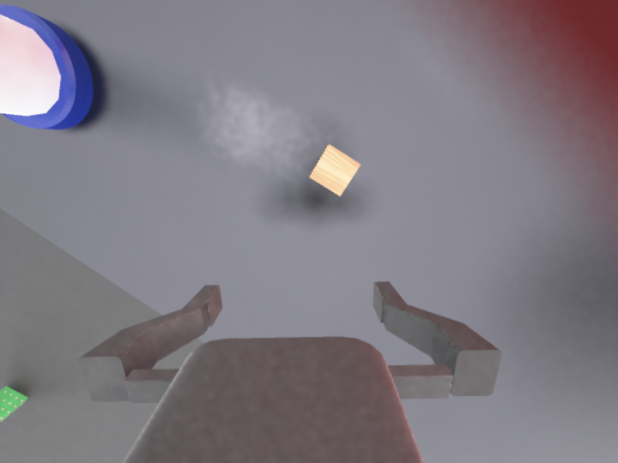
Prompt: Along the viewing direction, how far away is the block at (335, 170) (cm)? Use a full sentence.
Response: The depth of the block at (335, 170) is 21.2 centimeters.

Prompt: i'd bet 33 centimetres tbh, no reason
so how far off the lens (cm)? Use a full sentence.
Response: Along the camera's viewing axis, the block at (335, 170) is 21.2 centimeters out.

